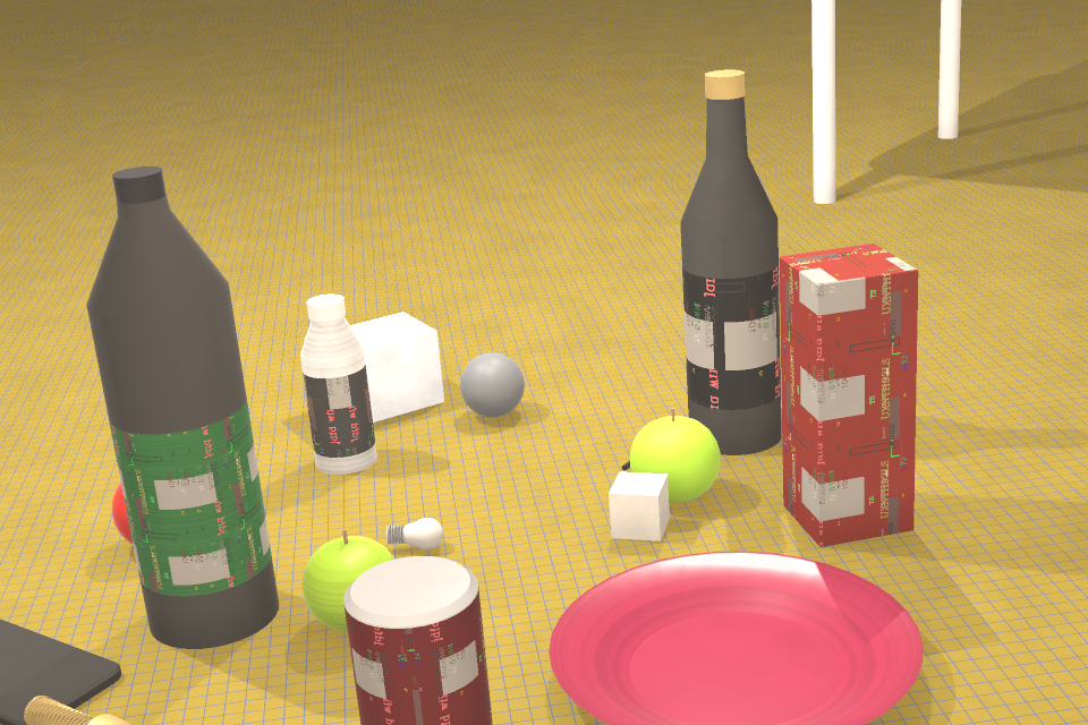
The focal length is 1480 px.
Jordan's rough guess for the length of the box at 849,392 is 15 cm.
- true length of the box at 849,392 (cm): 20.7
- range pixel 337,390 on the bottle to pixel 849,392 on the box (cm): 41.7
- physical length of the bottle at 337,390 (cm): 14.9
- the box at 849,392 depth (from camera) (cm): 100.5
